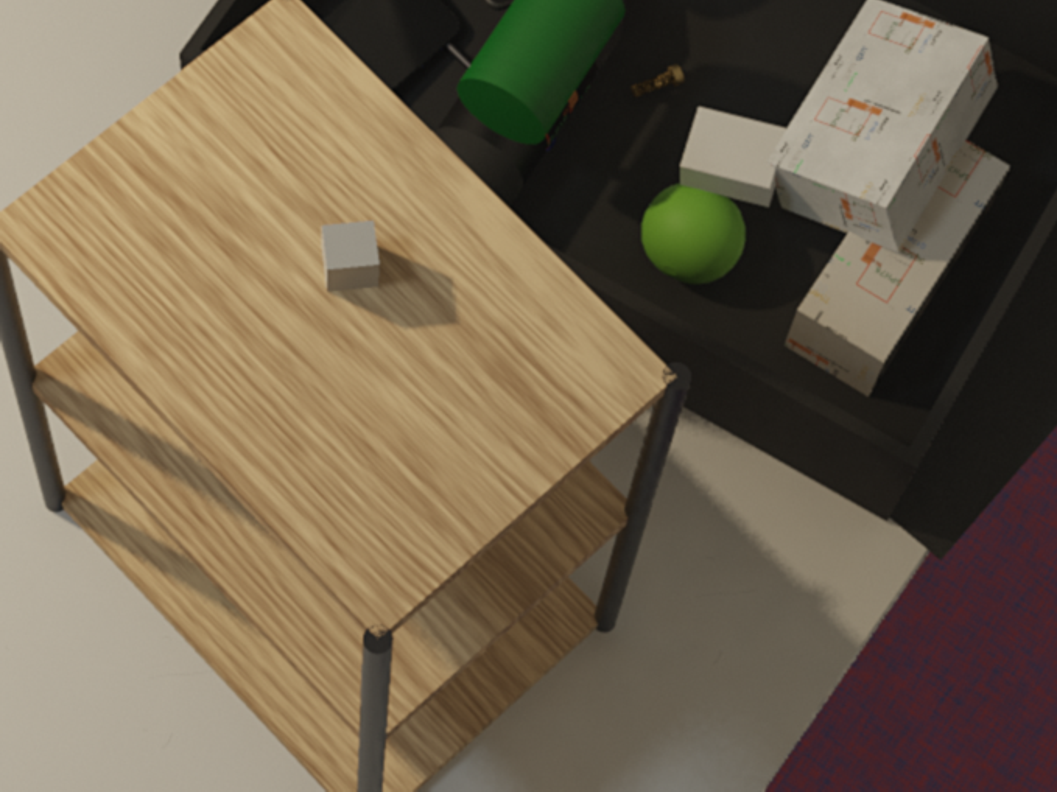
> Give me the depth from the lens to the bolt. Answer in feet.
About 7.6 feet
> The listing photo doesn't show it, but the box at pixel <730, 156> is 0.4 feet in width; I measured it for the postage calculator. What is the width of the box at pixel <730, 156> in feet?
0.4 feet
